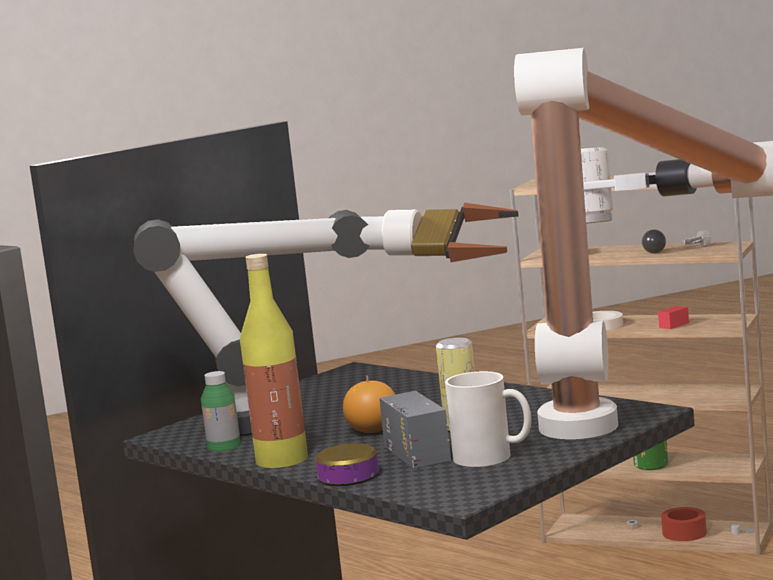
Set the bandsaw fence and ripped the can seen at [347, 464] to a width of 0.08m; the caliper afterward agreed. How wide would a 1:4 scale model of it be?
0.02m
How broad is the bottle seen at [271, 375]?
0.07m
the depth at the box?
1.91m
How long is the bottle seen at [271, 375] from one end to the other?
0.29m
